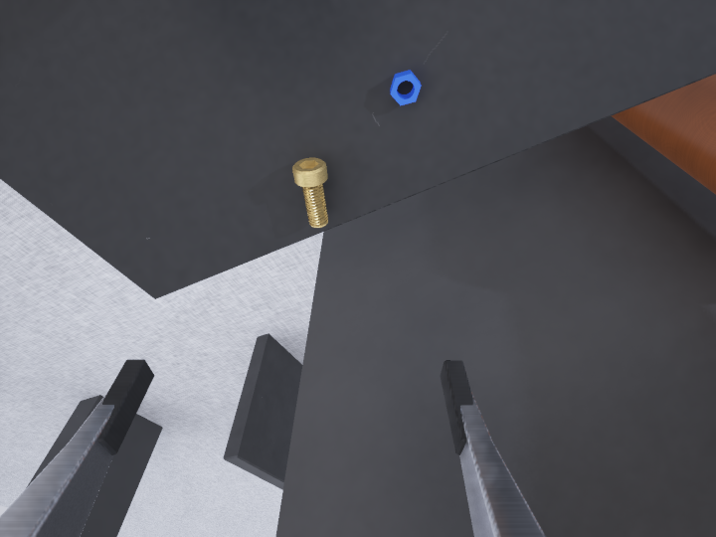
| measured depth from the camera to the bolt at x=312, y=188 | 20 cm |
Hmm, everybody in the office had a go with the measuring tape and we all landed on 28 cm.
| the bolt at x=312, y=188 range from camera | 28 cm |
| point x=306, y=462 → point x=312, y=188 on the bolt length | 42.6 cm |
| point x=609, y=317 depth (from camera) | 46.8 cm |
